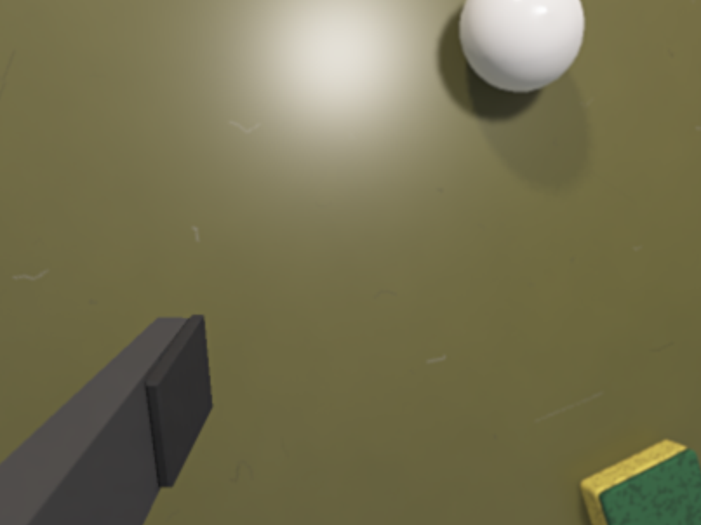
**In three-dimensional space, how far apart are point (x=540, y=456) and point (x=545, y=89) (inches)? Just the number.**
7.4

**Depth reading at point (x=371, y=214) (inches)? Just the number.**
14.1

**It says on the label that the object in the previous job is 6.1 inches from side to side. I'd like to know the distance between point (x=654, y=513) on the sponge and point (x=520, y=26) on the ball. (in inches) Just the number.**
9.7

